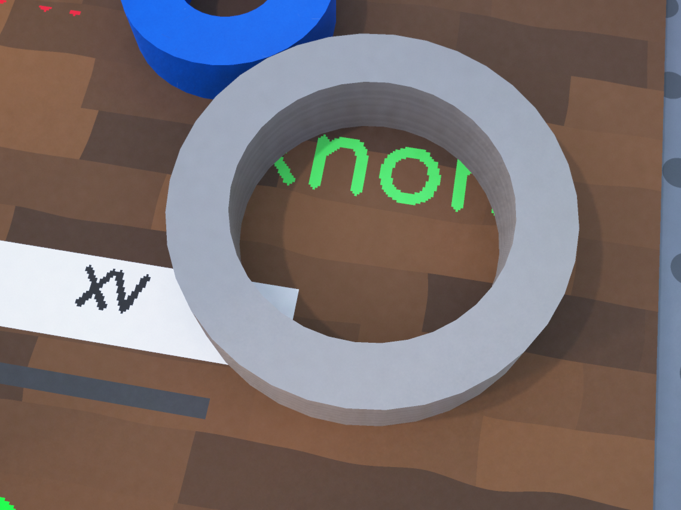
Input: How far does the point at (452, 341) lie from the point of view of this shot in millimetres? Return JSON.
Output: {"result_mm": 193}
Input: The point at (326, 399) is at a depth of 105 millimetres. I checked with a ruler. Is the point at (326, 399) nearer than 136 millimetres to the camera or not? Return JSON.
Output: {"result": true}
